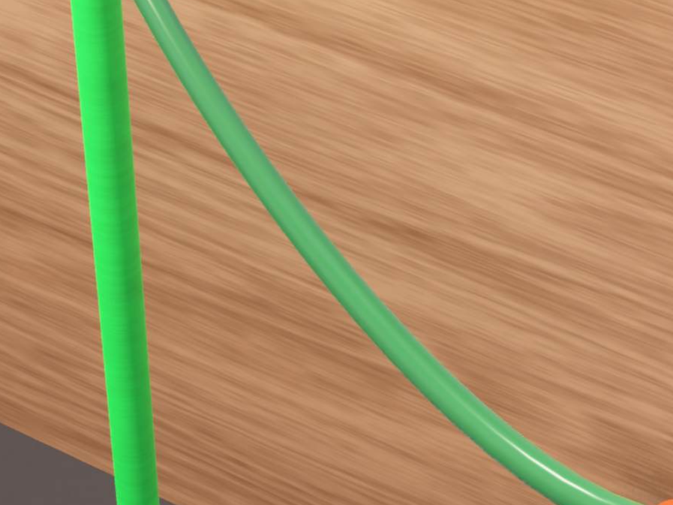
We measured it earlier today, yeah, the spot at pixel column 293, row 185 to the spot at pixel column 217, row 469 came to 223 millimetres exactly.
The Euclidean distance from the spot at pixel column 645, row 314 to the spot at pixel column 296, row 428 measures 242 millimetres.
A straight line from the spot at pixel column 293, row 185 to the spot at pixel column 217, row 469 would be 223 millimetres long.
